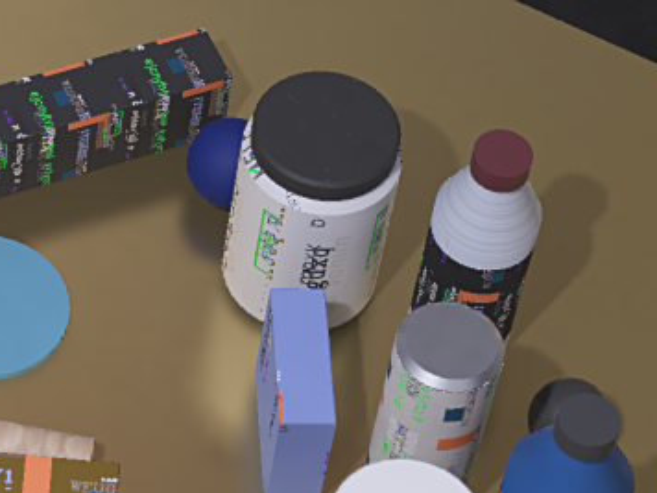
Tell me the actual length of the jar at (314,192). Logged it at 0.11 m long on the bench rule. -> 0.11 m
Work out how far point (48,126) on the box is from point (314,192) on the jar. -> 0.17 m
